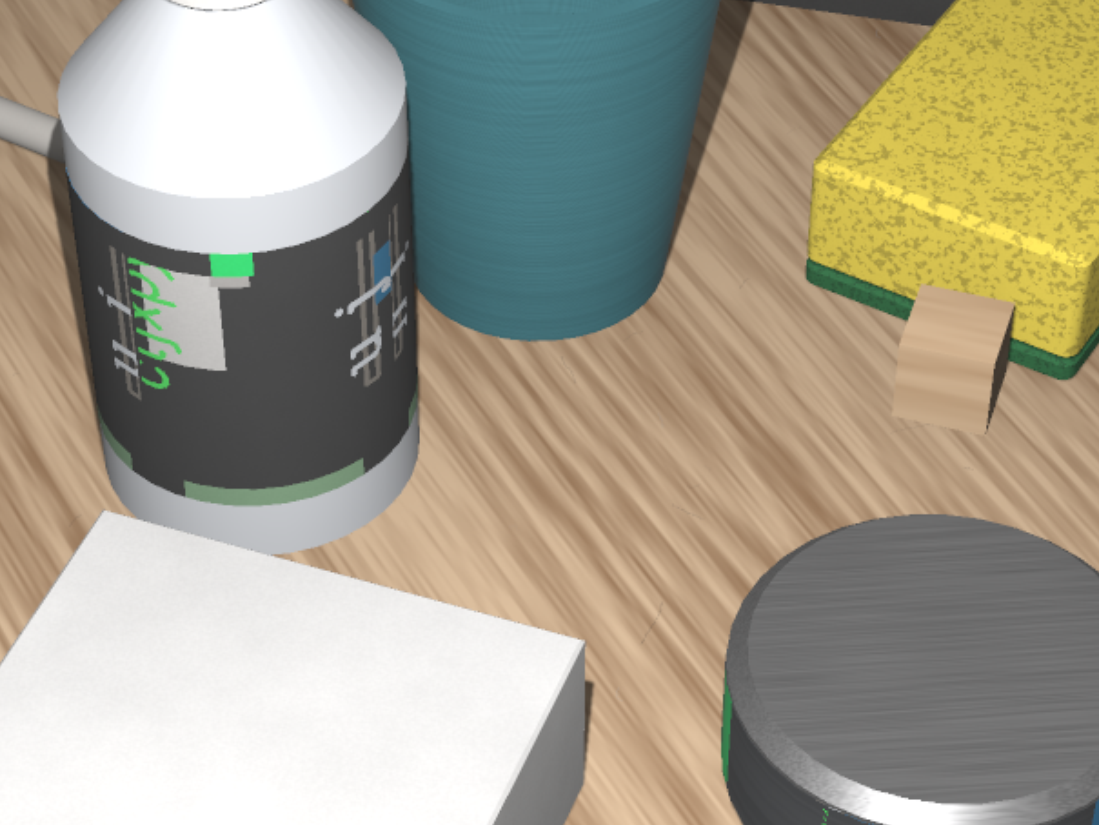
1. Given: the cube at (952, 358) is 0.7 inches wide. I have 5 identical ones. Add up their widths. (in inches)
It works out to 3.5 inches.
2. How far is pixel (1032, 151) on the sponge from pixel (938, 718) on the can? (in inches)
It comes to 5.2 inches.
